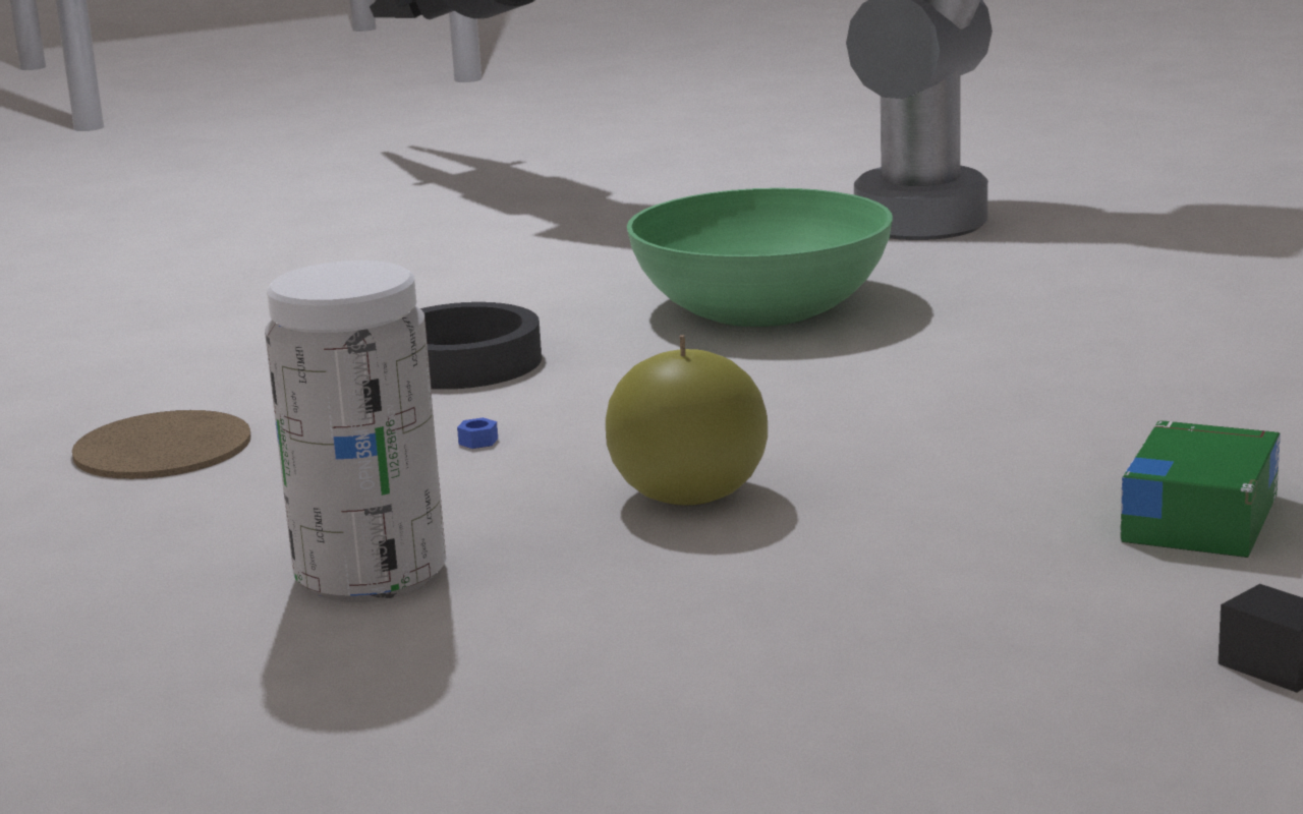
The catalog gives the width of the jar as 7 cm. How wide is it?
7 cm
